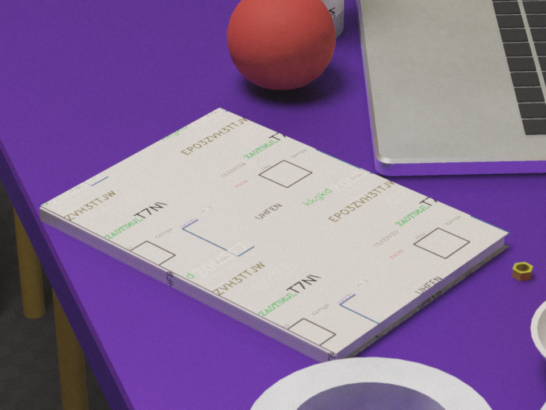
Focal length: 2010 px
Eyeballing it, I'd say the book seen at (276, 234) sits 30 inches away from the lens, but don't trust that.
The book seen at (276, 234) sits 41.6 inches from the camera.
